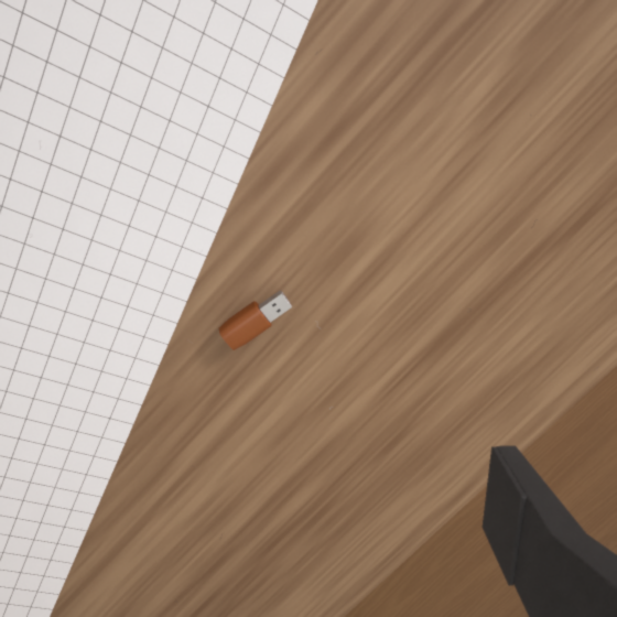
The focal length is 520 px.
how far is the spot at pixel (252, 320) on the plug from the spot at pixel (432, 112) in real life roughly 0.116 m
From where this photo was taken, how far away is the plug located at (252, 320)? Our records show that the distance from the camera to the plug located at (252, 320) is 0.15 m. That's 0.15 m.
